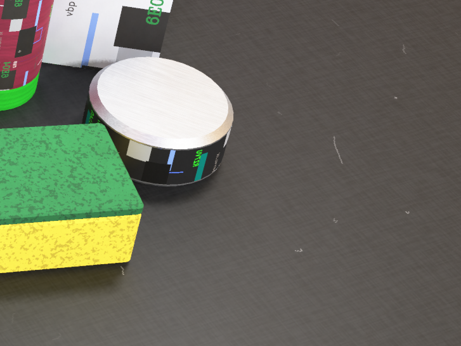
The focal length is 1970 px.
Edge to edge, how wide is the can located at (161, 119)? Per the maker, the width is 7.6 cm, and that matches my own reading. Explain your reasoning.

Physical size ≈ 7.6 cm (from the question)
So the width is 7.6 cm.
